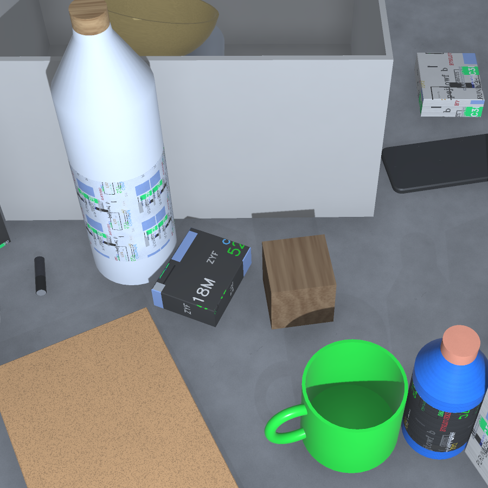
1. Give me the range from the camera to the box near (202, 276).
approximately 0.897 m
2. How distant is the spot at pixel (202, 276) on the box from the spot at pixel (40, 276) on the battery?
approximately 0.168 m
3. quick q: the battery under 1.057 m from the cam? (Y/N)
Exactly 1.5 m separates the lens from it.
N
